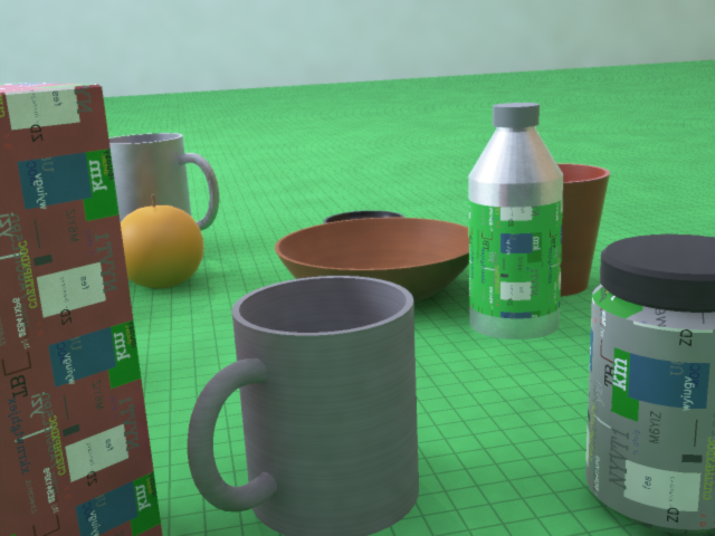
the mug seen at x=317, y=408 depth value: 31.3 centimeters.
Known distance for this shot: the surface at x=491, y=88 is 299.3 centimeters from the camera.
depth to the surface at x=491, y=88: 299.3 centimeters.
